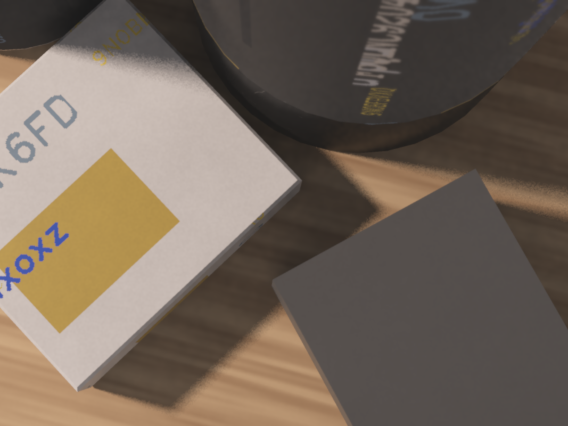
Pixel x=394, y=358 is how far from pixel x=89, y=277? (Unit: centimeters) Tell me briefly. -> As the crow flies, pixel x=89, y=277 to pixel x=394, y=358 is 8 cm.
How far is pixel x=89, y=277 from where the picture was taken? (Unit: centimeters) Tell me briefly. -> The distance between the lens and pixel x=89, y=277 is 26 cm.
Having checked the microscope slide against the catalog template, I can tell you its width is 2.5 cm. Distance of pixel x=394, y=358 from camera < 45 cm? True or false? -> True
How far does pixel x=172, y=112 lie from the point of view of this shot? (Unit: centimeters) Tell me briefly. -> Pixel x=172, y=112 is at a depth of 26 cm.
